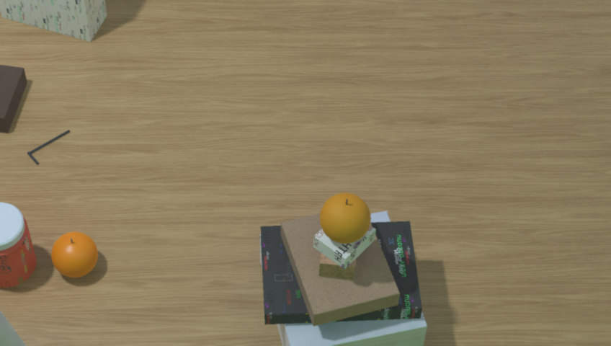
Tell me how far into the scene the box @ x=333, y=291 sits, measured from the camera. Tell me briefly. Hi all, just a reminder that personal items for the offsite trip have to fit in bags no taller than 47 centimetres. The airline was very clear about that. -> I'd estimate 157 centimetres.
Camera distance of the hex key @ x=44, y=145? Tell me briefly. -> I'd estimate 186 centimetres.
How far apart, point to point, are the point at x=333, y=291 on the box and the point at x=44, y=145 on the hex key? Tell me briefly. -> Roughly 55 centimetres.
